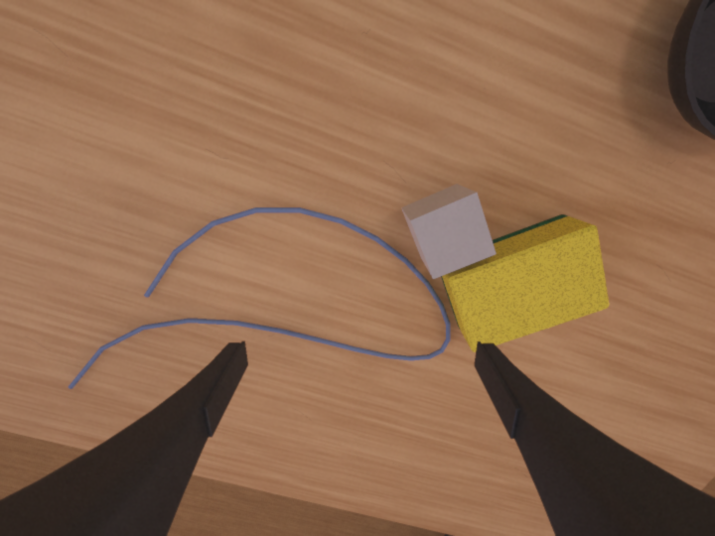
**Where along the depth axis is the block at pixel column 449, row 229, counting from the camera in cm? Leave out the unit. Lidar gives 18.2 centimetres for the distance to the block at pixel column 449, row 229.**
18.2

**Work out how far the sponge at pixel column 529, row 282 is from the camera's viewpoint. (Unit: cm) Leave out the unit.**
19.8

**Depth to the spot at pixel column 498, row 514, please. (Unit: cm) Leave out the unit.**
31.3

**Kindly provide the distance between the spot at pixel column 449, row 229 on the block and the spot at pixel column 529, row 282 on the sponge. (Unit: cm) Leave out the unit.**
6

